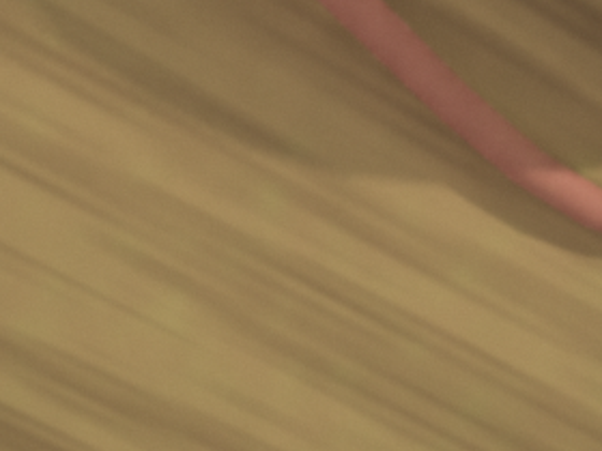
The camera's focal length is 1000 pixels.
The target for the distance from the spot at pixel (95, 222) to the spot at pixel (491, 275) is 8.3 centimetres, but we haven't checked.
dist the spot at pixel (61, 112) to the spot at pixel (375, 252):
5.7 centimetres
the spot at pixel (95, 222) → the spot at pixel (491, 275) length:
6.7 centimetres
